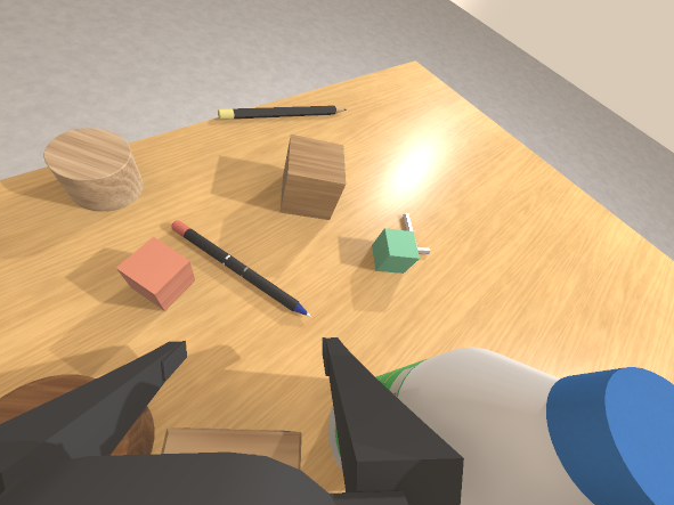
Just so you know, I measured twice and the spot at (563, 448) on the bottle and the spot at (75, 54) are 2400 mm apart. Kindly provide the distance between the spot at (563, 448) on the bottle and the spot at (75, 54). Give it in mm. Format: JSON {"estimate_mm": 2400}
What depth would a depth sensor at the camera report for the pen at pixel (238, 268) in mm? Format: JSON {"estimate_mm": 198}
